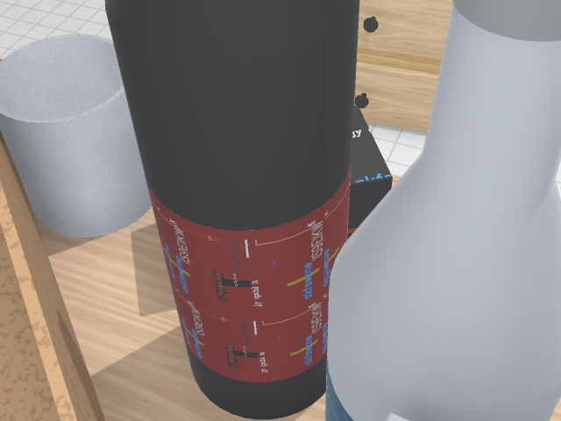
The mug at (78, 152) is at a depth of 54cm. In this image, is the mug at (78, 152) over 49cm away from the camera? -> Yes.
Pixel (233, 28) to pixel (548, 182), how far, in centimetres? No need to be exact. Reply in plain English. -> Taking depth into account, pixel (233, 28) and pixel (548, 182) are 13cm apart.
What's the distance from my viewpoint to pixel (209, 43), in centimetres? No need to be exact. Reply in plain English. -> Seen from the camera, pixel (209, 43) lies at a depth of 27cm.
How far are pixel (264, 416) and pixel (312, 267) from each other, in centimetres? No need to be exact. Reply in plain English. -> The direct distance between pixel (264, 416) and pixel (312, 267) works out to 15cm.
